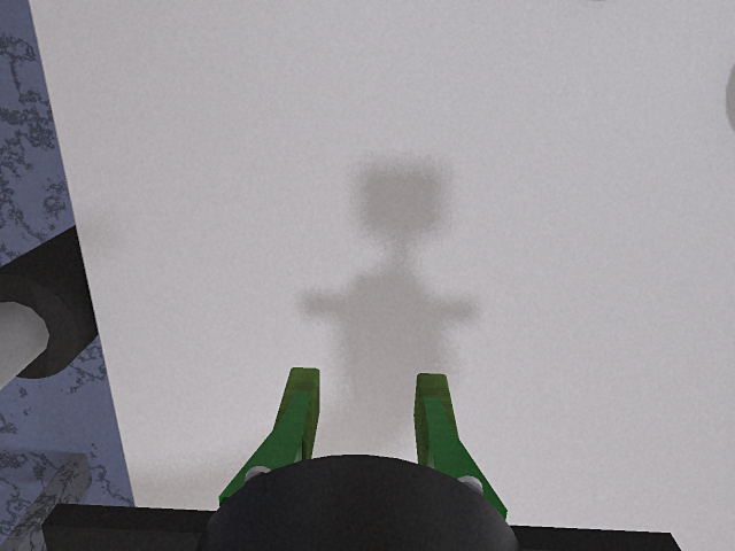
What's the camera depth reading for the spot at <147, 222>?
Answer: Approximately 15.3 inches.
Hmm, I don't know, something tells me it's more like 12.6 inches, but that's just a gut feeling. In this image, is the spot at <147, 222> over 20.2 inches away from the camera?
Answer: No.
